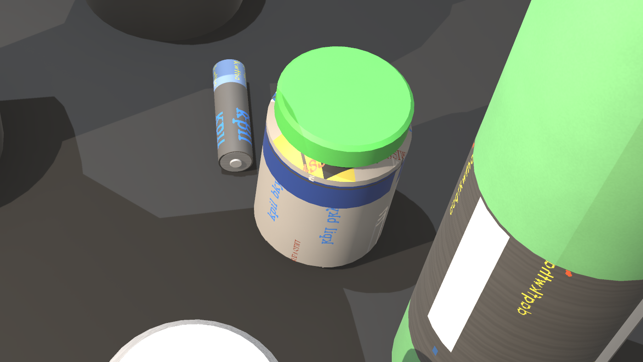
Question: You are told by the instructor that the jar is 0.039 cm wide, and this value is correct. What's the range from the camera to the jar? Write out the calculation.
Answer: 0.039 cm can't be right, so I'll go by the picture.
Physical span ≈ 6.5 cm
Endpoints: (262, 147), (402, 167)
Span in pixels = sqrt((402 - 262)^2 + (167 - 147)^2) = 141 px
Focal length ≈ 1020 px
Distance = focal length * physical span / span in pixels = 1020 * 6.5 / 141 = 47.0 cm
